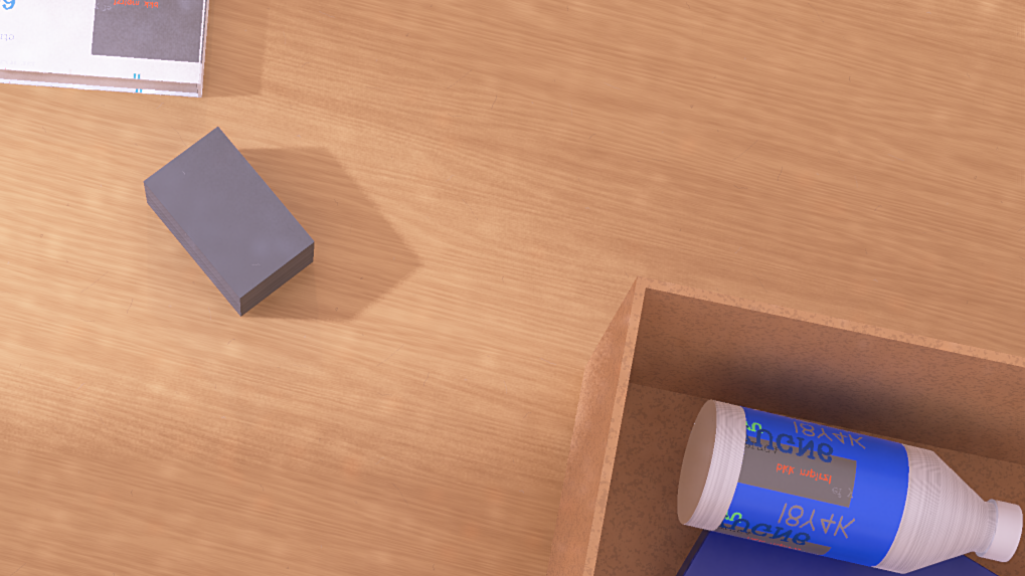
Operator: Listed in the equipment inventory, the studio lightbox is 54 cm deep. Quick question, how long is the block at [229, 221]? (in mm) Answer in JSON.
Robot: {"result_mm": 87}
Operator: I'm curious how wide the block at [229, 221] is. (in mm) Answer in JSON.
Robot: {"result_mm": 54}
